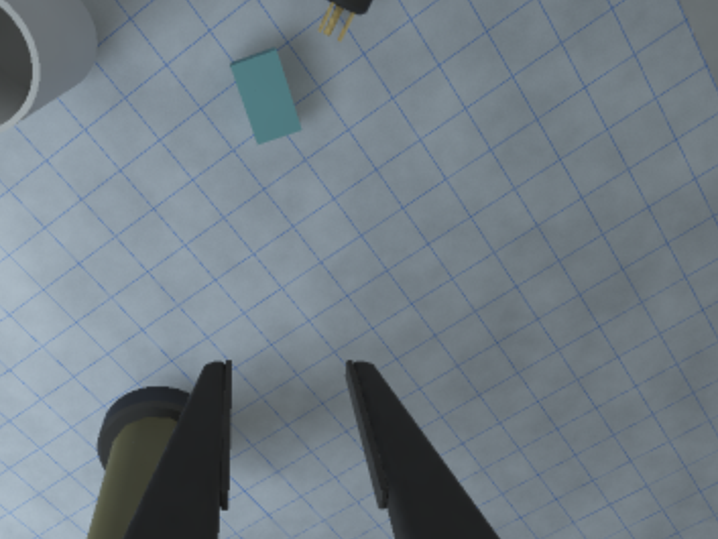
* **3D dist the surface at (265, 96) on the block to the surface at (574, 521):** 18 inches.
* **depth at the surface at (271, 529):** 20 inches.
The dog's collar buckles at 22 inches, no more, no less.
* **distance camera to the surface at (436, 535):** 4 inches.
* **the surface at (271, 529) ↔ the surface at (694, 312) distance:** 14 inches.
